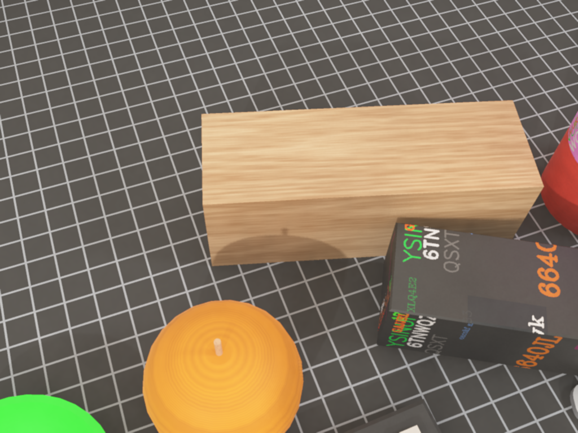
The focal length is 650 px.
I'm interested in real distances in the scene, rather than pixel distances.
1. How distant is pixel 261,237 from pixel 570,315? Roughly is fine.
Approximately 14 centimeters
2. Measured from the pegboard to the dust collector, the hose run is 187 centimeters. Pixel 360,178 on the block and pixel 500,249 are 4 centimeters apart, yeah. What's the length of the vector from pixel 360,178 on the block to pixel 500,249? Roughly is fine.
4 centimeters
